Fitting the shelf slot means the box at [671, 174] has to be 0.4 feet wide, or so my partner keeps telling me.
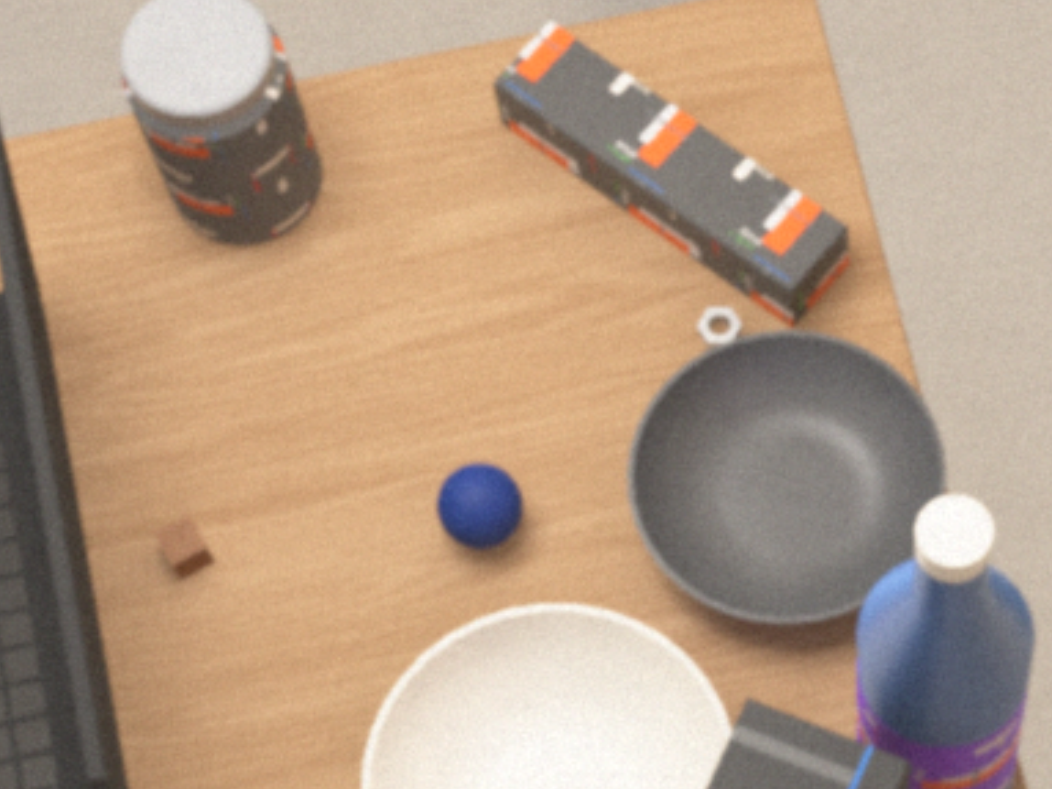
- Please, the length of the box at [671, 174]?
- about 0.7 feet
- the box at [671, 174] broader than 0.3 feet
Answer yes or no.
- no
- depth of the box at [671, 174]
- about 4.9 feet
